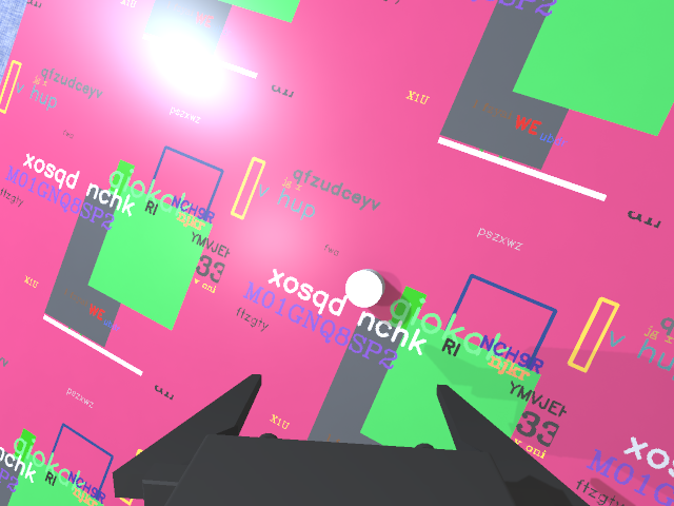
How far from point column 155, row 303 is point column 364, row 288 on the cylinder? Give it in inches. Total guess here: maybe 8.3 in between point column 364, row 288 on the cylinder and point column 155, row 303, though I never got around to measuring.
7.1
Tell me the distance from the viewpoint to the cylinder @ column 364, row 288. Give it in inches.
9.2
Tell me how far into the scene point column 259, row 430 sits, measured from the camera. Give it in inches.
10.8
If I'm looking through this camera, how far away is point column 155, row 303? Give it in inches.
11.6
